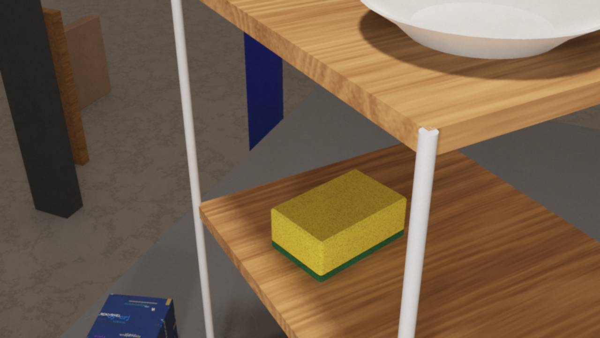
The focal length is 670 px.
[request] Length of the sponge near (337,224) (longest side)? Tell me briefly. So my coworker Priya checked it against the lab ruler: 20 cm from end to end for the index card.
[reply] Around 10.9 cm long.
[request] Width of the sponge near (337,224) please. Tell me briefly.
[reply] Maybe 7.3 cm.
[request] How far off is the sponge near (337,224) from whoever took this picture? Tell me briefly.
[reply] Estimated at 53.4 cm.
